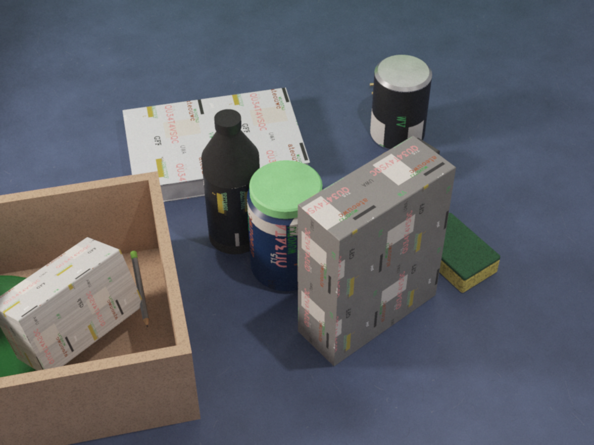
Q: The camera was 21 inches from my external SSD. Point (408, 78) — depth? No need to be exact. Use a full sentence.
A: Measured from the camera, point (408, 78) is 50 inches away.
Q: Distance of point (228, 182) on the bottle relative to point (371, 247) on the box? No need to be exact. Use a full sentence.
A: In the real scene, point (371, 247) on the box and point (228, 182) on the bottle are separated by 8 inches, point to point.
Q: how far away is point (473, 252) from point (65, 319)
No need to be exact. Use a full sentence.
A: The Euclidean distance from point (65, 319) to point (473, 252) measures 19 inches.
